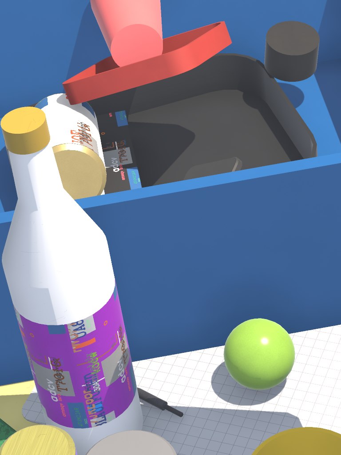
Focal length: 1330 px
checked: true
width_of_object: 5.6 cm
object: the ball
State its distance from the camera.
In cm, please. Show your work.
True size ~ 5.6 cm (from the question)
Endpoints: (224, 354), (294, 354)
Apparent size = 294 - 224 = 70 px
Depth = focal length * true size / apparent size = 1330 * 5.6 / 70 = 106.4 cm
